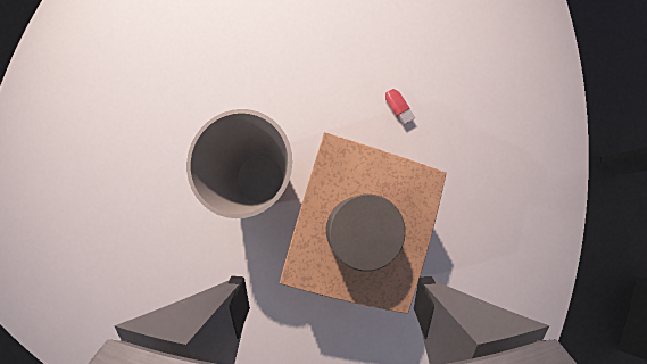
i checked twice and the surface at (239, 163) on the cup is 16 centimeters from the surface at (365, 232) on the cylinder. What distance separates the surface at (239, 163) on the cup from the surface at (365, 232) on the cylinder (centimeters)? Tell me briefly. That's given as 16 centimetres.
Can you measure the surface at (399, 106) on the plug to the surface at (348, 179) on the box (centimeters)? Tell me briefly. 13.7 centimetres
